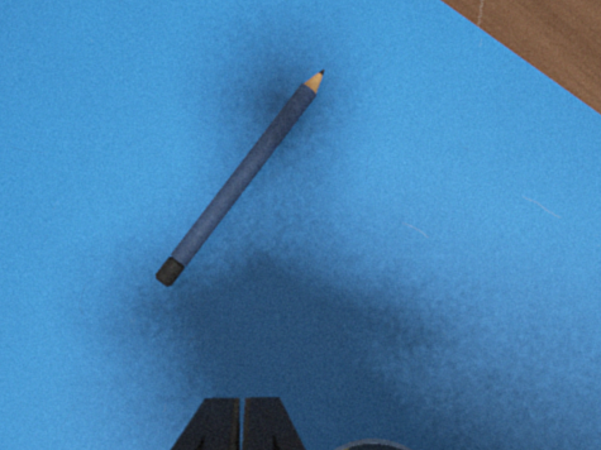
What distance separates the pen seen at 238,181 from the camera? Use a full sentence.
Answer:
In camera coordinates, the pen seen at 238,181 has a depth of 25cm.
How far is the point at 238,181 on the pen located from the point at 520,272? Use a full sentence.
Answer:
A string stretched from the point at 238,181 on the pen to the point at 520,272 would measure 10.1cm.
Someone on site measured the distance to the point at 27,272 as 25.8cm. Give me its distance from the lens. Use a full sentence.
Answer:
The distance from the camera to the point at 27,272 is 25.8cm.
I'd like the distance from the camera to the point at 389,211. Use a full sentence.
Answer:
In camera coordinates, the point at 389,211 has a depth of 25cm.
